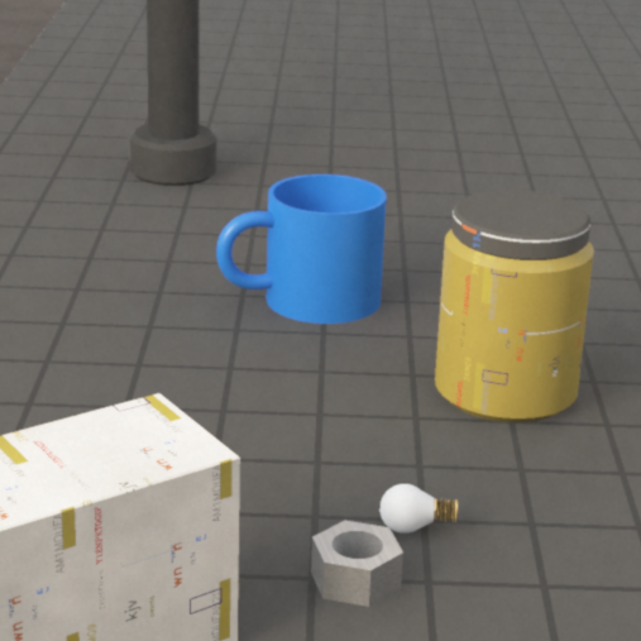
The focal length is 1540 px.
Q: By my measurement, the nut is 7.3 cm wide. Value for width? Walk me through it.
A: True size ≈ 7.3 cm (from the question)
So the width is 7.3 cm.
